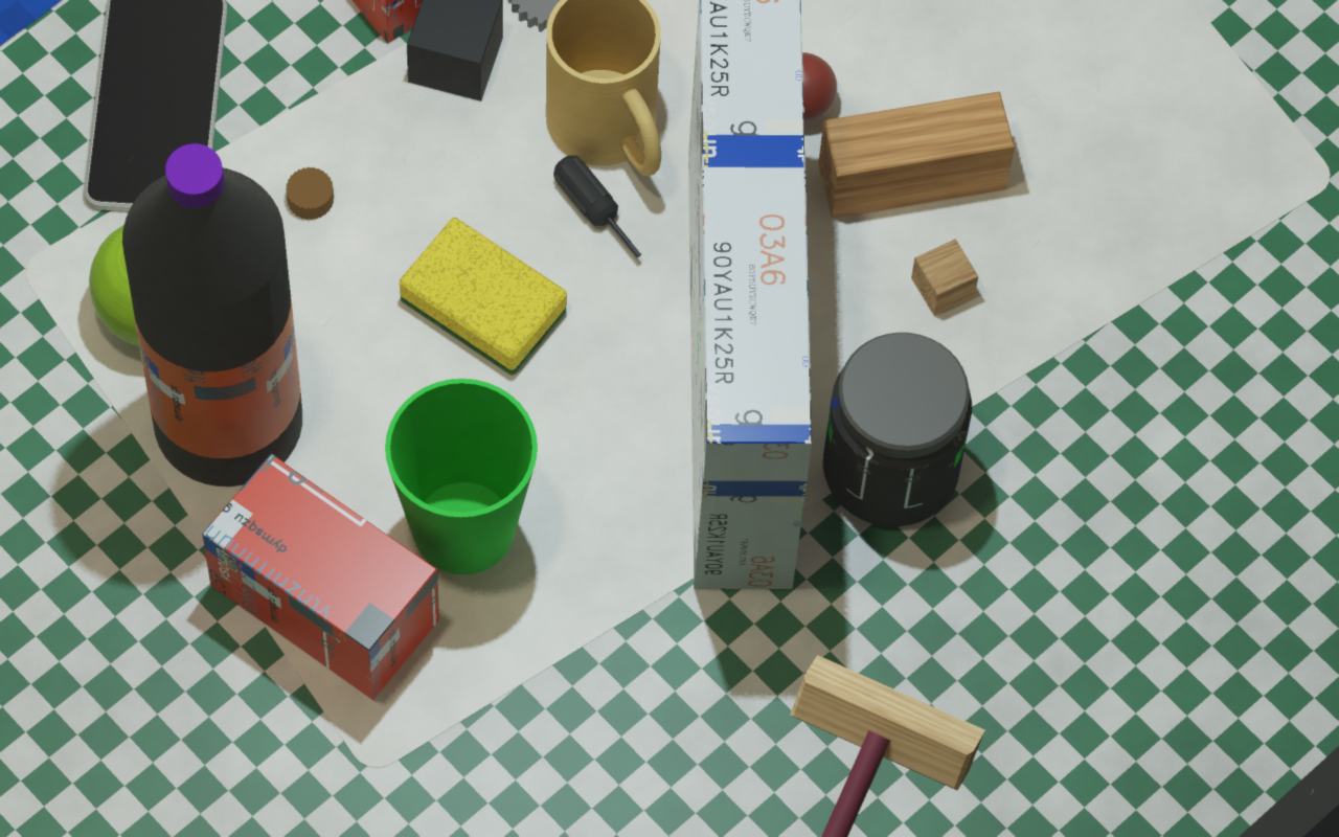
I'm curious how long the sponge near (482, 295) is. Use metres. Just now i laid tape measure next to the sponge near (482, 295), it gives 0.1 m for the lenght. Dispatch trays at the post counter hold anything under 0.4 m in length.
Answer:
0.1 m, going by the figure you gave.
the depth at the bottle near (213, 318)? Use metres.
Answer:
The depth is 2.8 m.
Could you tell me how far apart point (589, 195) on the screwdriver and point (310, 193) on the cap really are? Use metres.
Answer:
0.2 m
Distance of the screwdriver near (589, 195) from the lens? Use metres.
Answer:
That's 3.1 m.
